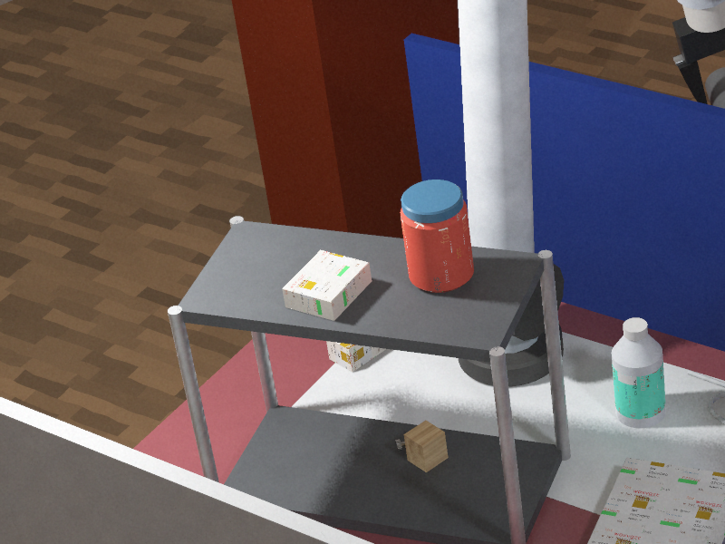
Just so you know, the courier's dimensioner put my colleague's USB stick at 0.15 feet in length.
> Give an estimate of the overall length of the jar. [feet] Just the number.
0.4
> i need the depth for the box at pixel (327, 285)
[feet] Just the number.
8.3
